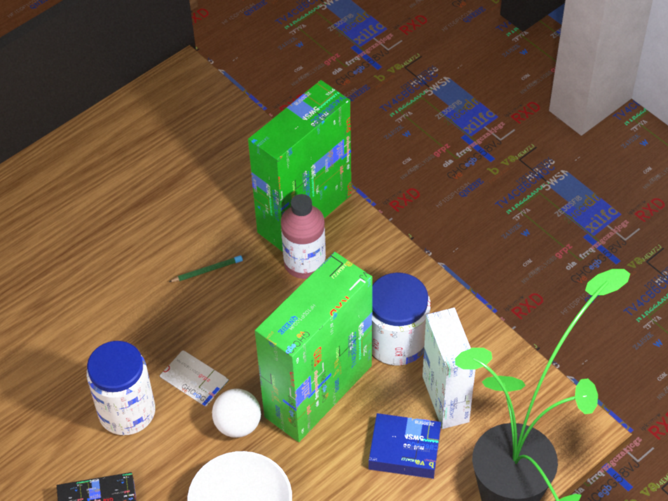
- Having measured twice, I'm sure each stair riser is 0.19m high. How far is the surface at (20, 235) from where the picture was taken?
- about 2.28m
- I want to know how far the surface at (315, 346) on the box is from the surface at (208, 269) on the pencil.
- about 0.36m
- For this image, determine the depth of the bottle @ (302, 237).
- about 2.14m
